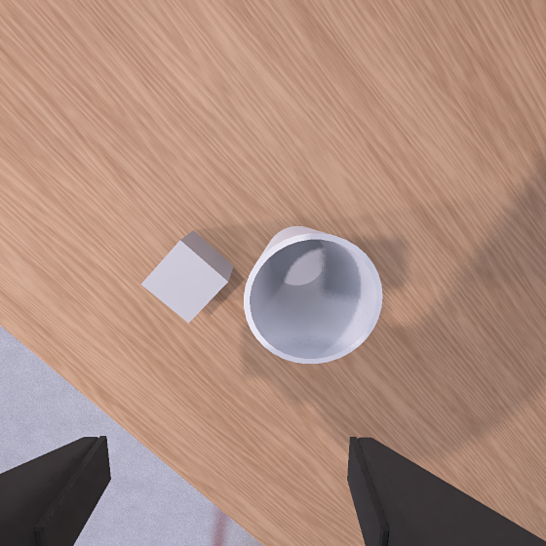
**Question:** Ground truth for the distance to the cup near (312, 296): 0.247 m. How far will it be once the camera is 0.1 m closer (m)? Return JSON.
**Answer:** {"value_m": 0.147}

